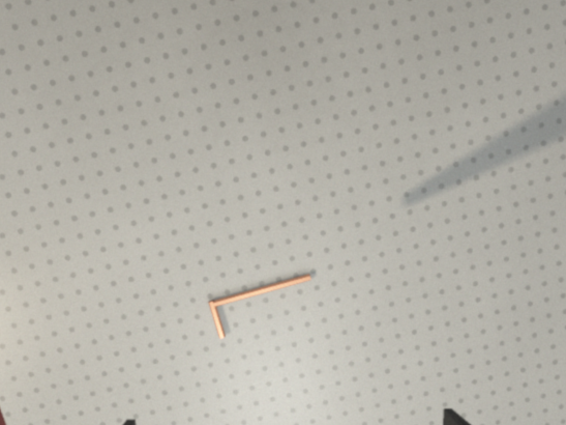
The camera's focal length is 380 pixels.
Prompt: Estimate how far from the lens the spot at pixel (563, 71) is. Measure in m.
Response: 0.215

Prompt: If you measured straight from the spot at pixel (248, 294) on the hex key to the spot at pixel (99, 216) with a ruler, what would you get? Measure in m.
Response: 0.093

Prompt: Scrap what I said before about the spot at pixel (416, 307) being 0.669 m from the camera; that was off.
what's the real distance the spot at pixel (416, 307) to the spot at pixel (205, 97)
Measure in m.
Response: 0.168

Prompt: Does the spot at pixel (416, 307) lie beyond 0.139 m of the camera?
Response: Yes.

